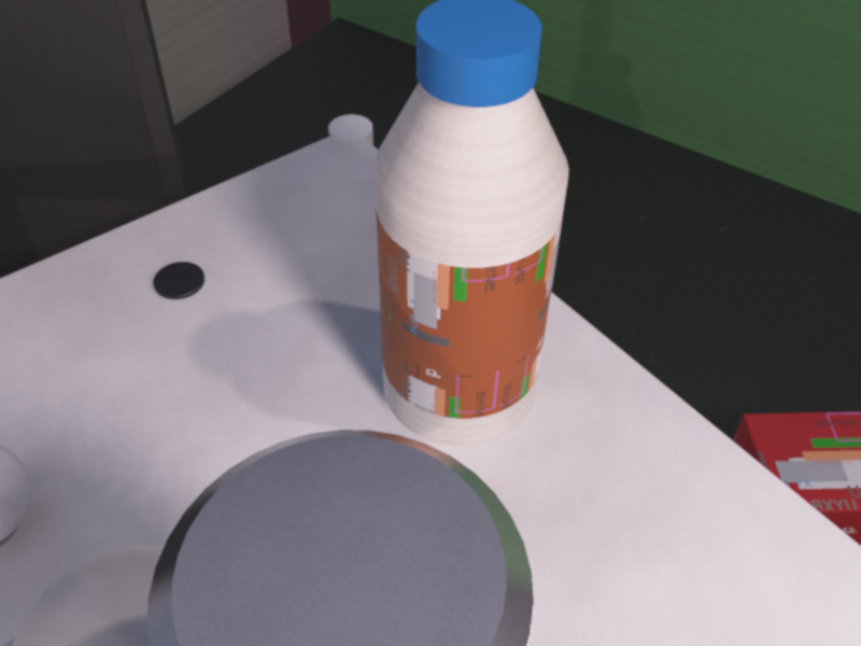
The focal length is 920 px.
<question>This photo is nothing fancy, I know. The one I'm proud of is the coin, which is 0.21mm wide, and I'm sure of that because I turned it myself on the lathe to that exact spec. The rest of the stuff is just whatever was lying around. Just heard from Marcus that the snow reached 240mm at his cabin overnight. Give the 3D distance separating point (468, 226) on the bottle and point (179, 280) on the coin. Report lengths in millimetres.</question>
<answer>~158mm.</answer>
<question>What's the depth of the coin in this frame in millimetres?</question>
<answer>~350mm.</answer>
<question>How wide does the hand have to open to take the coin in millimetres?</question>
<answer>About 20mm, going by the photo. Is 0.21mm a typo?</answer>
